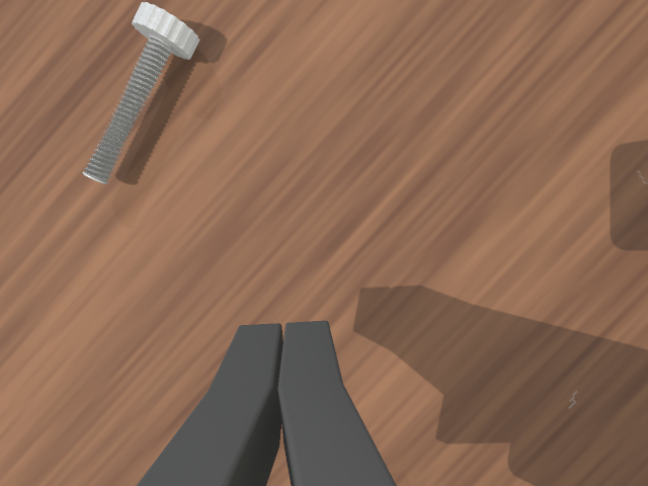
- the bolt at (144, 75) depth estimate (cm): 13.6
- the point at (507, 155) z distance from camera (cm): 14
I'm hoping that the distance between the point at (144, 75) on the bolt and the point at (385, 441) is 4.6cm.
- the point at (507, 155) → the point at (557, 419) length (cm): 8.5
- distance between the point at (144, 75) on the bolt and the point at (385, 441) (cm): 13.9
